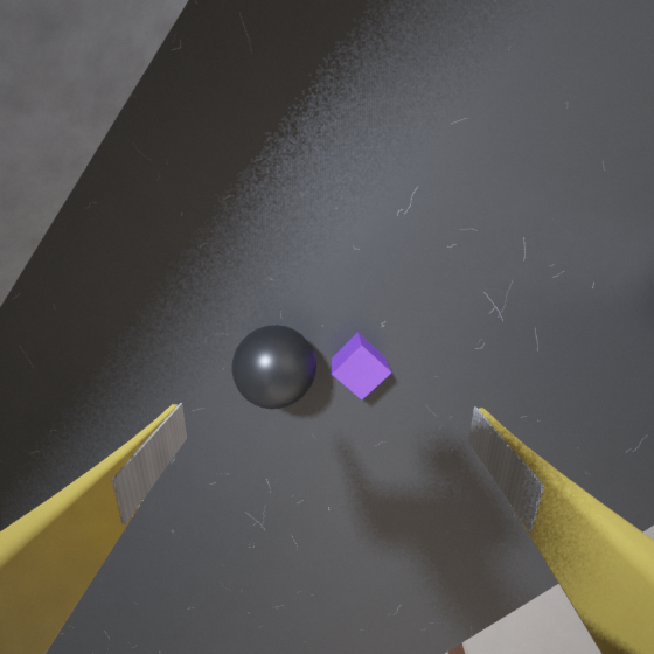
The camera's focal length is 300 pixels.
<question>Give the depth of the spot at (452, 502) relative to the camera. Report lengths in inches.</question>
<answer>12.7 inches</answer>
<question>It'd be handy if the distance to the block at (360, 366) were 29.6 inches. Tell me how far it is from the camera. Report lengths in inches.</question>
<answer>9.5 inches</answer>
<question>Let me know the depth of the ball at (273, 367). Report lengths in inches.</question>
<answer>8.3 inches</answer>
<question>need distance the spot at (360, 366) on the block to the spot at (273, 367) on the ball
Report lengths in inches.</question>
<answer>2.8 inches</answer>
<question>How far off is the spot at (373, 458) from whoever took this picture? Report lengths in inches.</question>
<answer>12.1 inches</answer>
